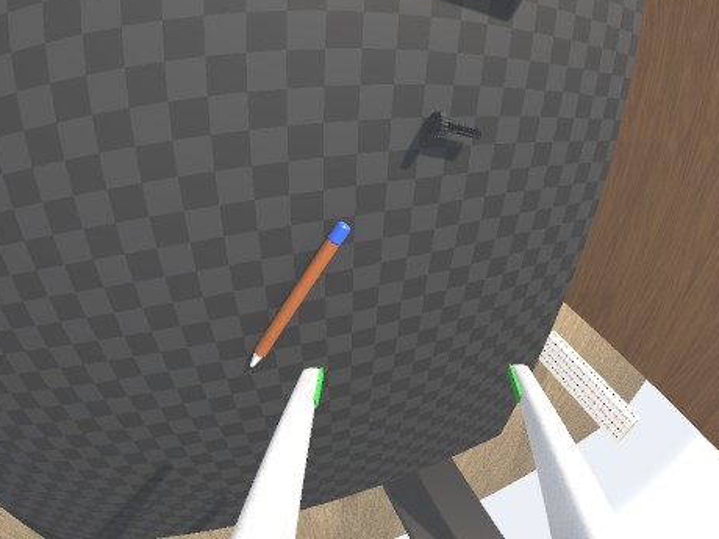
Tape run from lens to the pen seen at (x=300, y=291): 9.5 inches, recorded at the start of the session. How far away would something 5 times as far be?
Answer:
That would be 47.5 inches.
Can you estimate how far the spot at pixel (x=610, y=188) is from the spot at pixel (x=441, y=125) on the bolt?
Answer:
It comes to 24.1 inches.
